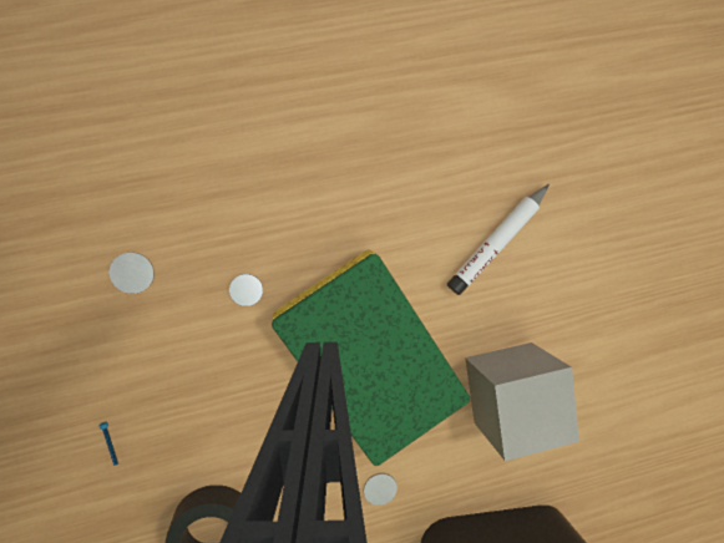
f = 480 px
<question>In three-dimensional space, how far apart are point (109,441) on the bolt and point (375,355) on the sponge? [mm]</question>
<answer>164 millimetres</answer>
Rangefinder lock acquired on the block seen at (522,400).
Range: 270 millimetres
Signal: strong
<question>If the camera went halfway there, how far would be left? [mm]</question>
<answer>135 millimetres</answer>
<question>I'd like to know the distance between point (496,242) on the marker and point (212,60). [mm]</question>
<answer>191 millimetres</answer>
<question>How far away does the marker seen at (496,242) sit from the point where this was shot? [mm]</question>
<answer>291 millimetres</answer>
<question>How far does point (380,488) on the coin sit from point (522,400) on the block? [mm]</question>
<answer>113 millimetres</answer>
